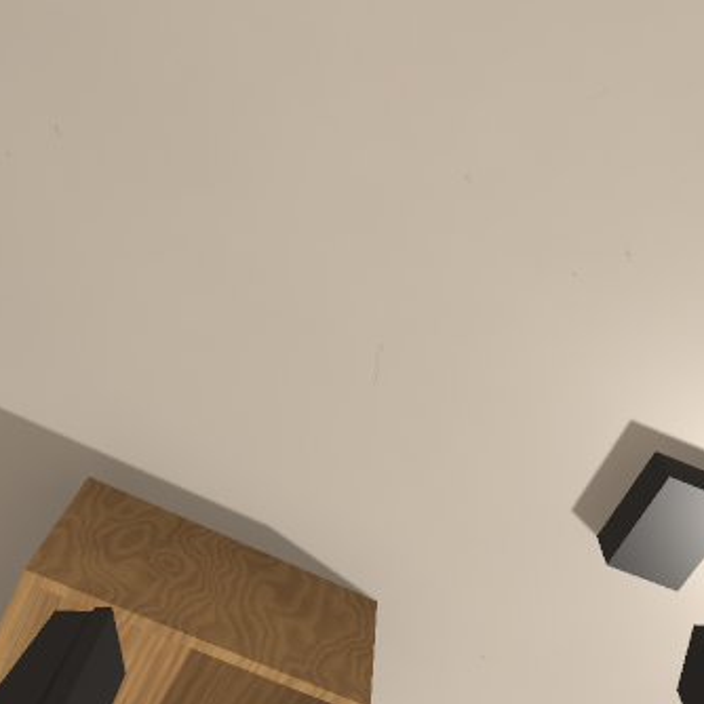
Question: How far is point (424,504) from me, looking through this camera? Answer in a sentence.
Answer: Point (424,504) sits 27.9cm from the camera.

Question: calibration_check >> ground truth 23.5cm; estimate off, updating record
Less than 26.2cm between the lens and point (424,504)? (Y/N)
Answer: Y.

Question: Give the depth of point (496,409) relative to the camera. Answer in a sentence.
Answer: The range from the camera to point (496,409) is 21.9cm.

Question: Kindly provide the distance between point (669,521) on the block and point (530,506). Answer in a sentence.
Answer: A string stretched from point (669,521) on the block to point (530,506) would measure 4.2cm.

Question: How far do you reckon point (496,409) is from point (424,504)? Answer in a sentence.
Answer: Measured point to point, point (496,409) and point (424,504) are 4.1cm apart.

